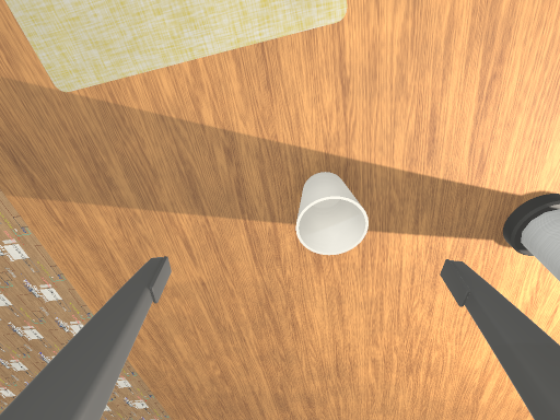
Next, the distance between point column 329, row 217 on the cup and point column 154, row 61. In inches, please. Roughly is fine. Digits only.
10
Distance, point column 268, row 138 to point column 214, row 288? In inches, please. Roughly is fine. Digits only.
10
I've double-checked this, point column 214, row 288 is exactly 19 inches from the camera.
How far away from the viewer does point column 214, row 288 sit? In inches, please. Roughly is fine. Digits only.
19
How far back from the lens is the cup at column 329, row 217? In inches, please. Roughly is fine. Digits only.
15
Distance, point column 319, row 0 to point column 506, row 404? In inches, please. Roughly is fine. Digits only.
34
